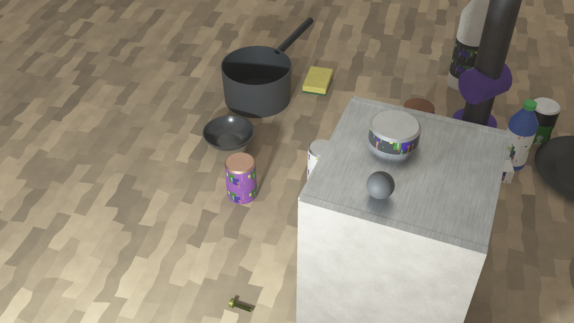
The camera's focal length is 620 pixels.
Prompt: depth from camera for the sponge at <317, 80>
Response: About 1832 mm from the camera.

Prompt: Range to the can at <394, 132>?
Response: 1007 mm.

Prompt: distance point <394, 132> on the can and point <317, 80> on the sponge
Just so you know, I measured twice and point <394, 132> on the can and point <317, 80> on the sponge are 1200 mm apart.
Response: 1200 mm, as you mentioned.

